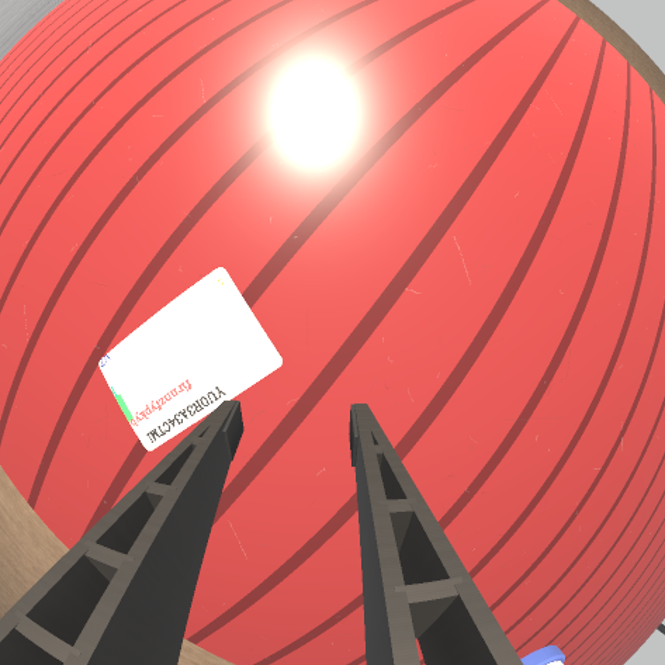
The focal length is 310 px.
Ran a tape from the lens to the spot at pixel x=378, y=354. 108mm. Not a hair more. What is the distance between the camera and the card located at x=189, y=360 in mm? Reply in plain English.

That's 103mm.

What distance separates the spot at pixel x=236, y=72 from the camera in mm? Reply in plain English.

The camera is 109mm from the spot at pixel x=236, y=72.

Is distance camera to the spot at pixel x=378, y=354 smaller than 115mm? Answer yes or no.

Yes

